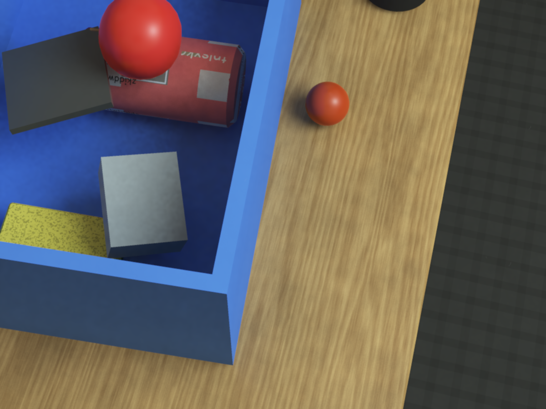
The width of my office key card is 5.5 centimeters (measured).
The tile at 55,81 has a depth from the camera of 85.7 centimeters.
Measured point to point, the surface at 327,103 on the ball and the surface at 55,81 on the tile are 25.2 centimeters apart.
